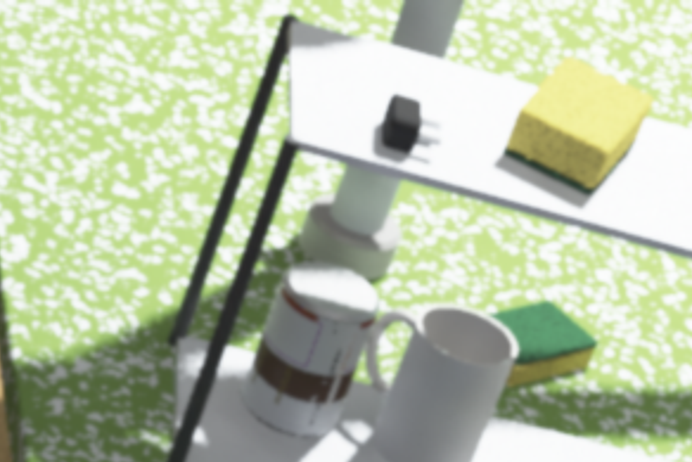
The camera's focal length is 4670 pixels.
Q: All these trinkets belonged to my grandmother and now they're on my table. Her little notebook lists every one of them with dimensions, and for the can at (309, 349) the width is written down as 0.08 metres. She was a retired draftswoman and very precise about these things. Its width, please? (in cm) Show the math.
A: True span = 8.0 cm (given)
There's nothing to calculate: the width is 8.0 cm.
